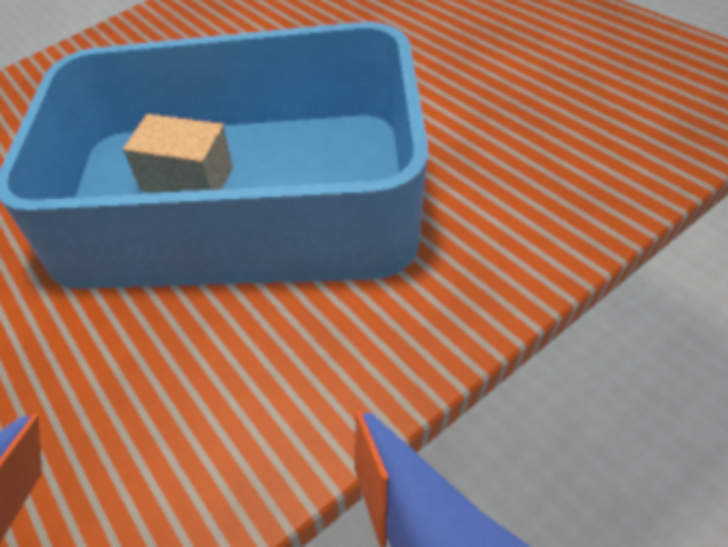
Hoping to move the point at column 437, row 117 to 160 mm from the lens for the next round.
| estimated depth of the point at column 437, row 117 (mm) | 475 |
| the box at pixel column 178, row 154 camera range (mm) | 387 |
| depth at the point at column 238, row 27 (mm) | 560 |
